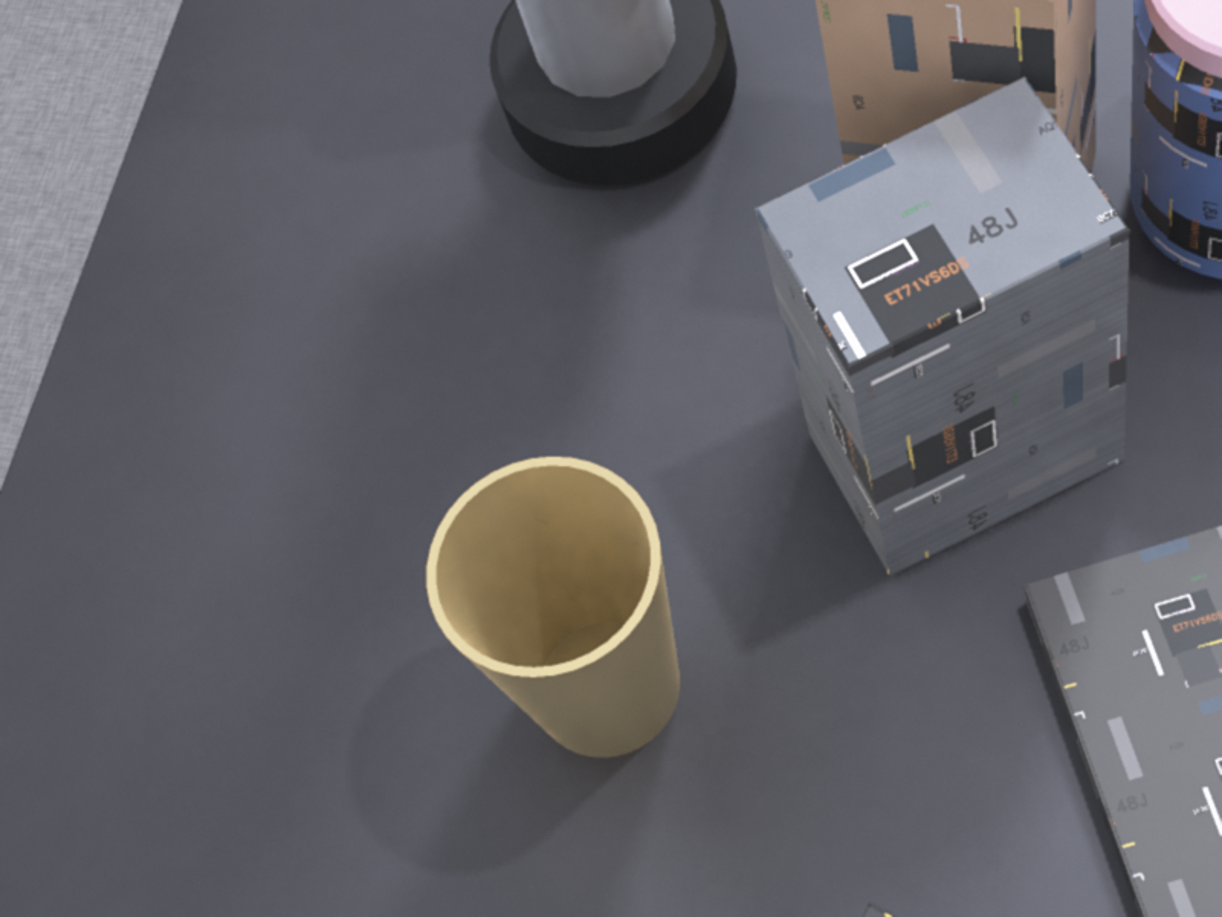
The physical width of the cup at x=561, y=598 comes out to 6.9 cm.
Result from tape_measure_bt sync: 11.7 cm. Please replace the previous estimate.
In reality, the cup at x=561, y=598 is 11.7 cm wide.
